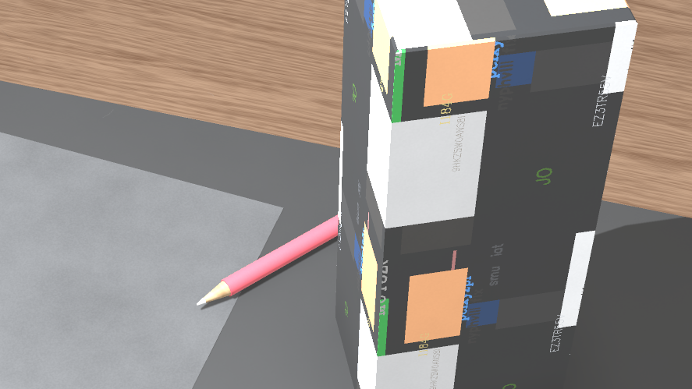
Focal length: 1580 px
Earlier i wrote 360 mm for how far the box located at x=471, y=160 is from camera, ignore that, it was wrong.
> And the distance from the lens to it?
approximately 489 mm
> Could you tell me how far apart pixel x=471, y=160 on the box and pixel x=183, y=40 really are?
approximately 1379 mm
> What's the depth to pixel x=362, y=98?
approximately 512 mm
